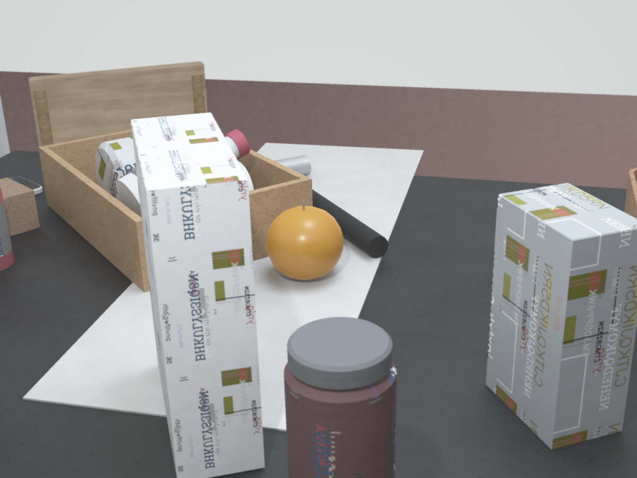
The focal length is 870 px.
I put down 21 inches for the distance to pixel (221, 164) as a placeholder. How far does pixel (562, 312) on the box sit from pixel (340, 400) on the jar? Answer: approximately 7.4 inches
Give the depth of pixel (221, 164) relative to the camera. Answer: approximately 21.4 inches
